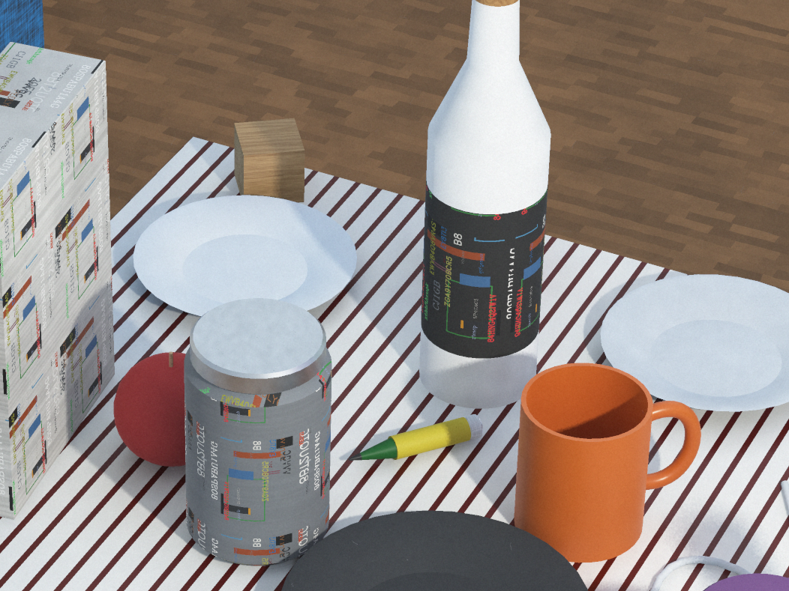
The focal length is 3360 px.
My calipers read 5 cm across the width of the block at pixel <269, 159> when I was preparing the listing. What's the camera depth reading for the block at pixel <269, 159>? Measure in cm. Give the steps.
Actual span = 5.0 cm (as stated)
Opposite edges: (234, 160), (304, 160)
Span in the image = 304 - 234 = 70 px
Depth = focal length · actual span / span in the image = 3360 · 5.0 / 70 = 240.0 cm
